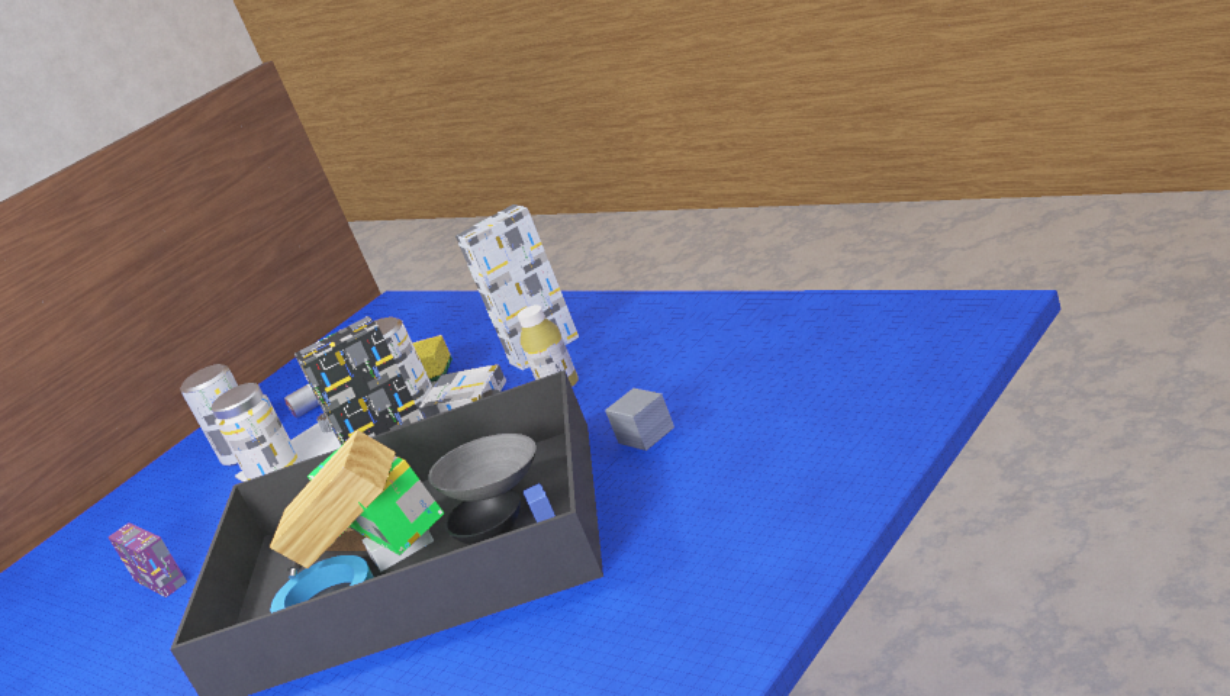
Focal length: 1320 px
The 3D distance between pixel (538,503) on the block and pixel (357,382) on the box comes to 30 centimeters.
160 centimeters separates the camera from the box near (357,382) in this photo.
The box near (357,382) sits 160 centimeters from the camera.
